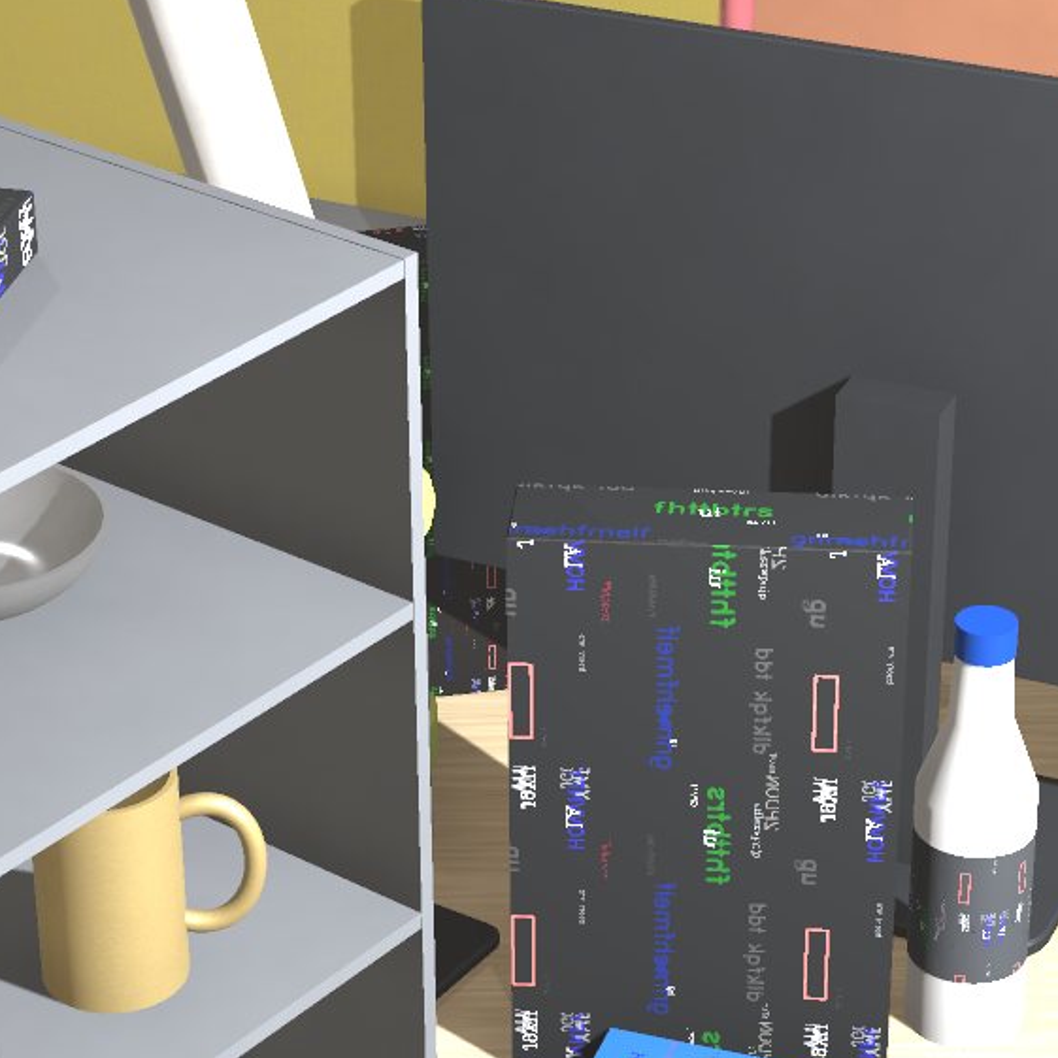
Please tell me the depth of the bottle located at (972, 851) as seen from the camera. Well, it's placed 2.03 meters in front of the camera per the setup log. 2.03 meters
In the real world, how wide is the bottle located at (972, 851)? 0.06 meters
